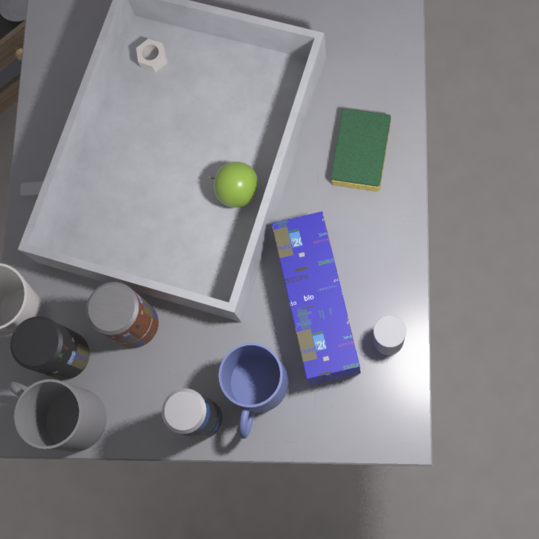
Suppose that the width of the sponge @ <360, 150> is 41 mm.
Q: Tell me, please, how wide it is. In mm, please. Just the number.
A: 41
